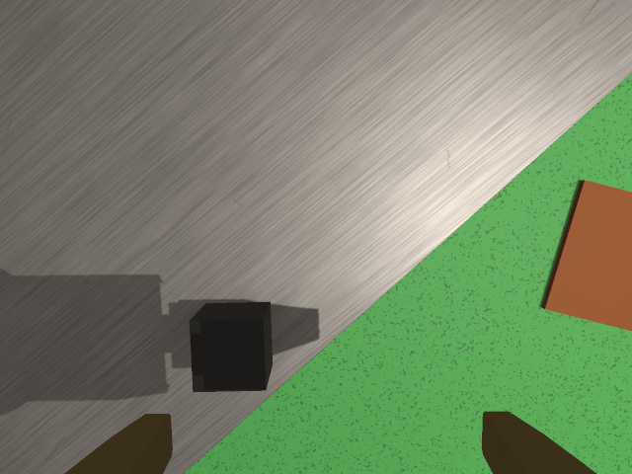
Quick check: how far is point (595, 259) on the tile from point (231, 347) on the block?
203 mm
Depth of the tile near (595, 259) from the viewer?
282 mm
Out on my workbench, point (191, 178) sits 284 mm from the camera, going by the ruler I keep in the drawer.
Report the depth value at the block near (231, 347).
256 mm
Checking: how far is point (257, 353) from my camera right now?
256 mm
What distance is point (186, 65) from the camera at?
278 mm
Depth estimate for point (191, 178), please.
284 mm
